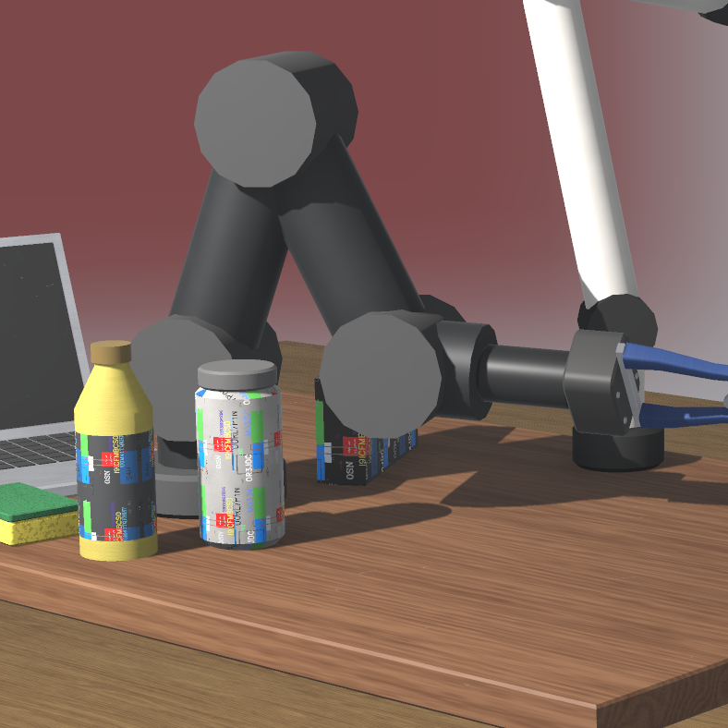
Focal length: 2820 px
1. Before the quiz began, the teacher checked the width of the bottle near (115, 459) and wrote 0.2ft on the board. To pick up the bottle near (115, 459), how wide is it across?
0.2ft.
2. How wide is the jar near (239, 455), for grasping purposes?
0.2ft.
